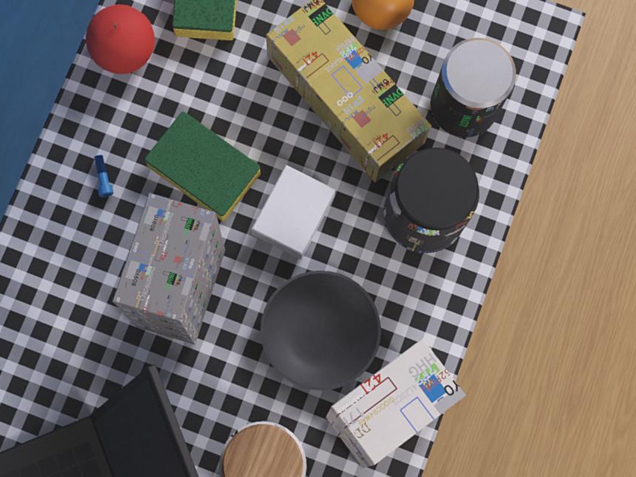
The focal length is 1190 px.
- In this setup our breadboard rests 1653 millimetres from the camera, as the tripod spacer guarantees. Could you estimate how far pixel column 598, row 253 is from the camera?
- Around 1960 millimetres.
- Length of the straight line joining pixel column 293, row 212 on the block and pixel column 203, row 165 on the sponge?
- Around 107 millimetres.
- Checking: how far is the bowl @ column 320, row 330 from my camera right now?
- Around 1238 millimetres.
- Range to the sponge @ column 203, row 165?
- Around 1247 millimetres.
